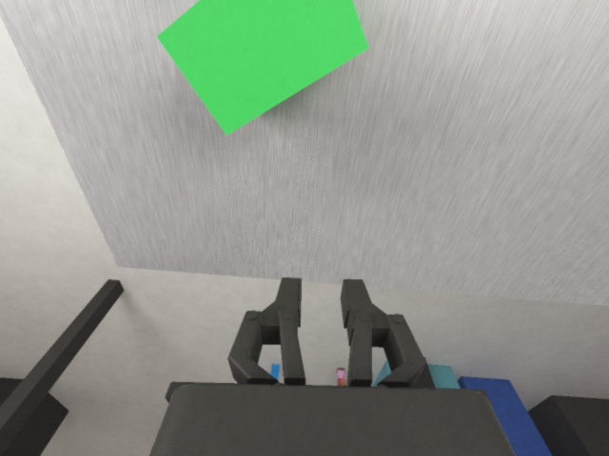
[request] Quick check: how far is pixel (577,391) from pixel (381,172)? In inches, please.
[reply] around 103.5 inches
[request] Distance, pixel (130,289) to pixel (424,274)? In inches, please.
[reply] around 56.5 inches
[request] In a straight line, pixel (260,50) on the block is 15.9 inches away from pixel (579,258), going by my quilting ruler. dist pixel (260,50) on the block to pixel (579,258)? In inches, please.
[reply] 15.9 inches
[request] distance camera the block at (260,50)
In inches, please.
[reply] around 5.4 inches
